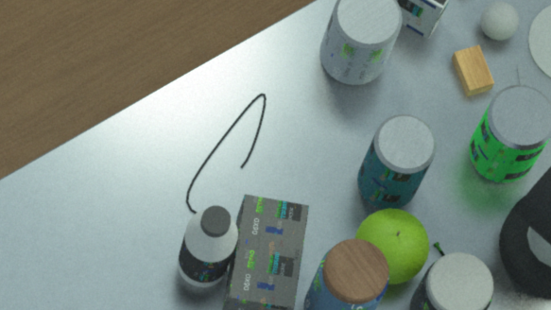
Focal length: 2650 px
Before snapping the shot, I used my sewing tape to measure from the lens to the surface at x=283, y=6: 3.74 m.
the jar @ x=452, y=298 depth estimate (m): 2.72
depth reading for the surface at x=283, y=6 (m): 3.74
